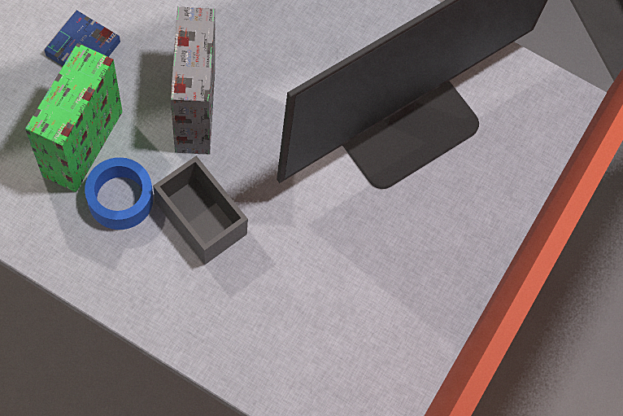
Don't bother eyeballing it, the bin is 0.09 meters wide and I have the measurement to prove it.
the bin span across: 0.09 meters
